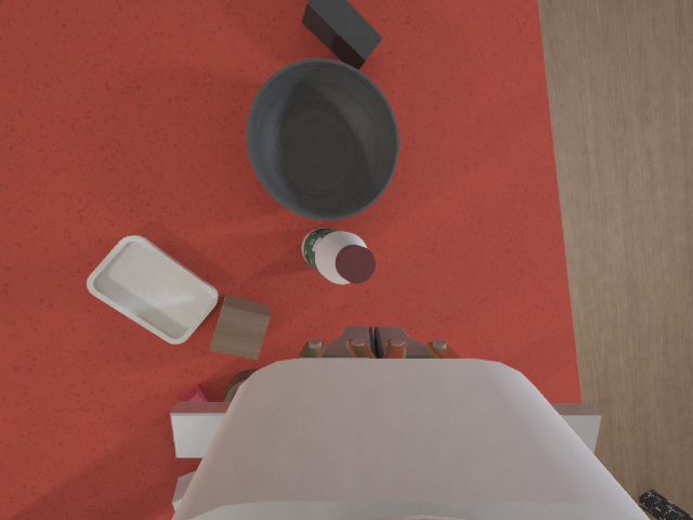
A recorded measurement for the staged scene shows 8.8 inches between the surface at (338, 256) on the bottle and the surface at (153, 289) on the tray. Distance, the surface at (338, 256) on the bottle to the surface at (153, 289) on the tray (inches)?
8.8
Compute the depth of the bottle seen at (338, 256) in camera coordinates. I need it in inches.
11.7
